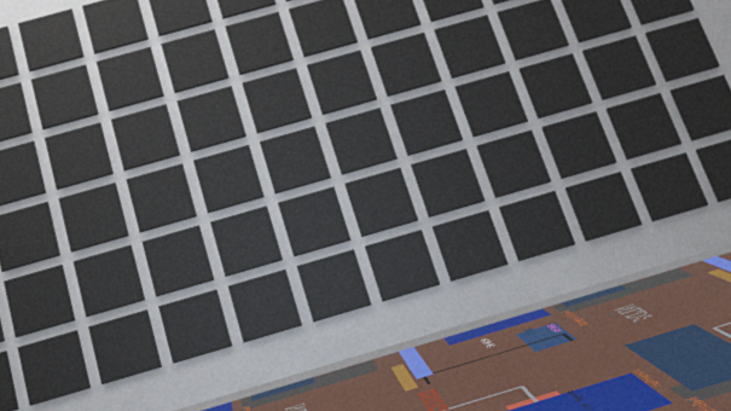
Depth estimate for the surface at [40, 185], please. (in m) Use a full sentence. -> The distance from the camera to the surface at [40, 185] is 0.338 metres.
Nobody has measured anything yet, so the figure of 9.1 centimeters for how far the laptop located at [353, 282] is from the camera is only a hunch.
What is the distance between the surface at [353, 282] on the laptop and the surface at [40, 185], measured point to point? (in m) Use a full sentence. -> Taking depth into account, the surface at [353, 282] on the laptop and the surface at [40, 185] are 0.091 metres apart.
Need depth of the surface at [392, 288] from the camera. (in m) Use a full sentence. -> The surface at [392, 288] has a depth from the camera of 0.326 metres.
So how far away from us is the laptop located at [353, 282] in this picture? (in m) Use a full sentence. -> The camera is separated from the laptop located at [353, 282] by 0.326 metres.
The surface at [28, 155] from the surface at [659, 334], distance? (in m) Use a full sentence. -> The 3D distance between the surface at [28, 155] and the surface at [659, 334] comes to 0.179 metres.
